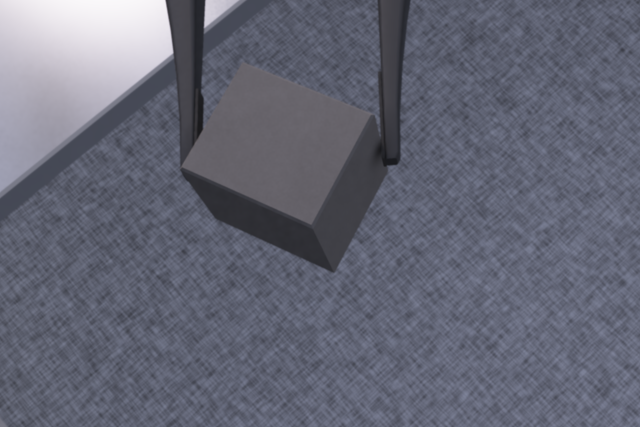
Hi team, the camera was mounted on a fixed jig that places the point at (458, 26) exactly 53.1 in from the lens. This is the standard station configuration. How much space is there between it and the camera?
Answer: No need to estimate: it's 53.1 in.
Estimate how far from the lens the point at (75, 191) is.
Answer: The camera is 50.5 in from the point at (75, 191).
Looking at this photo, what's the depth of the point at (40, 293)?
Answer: The depth is 49 in.
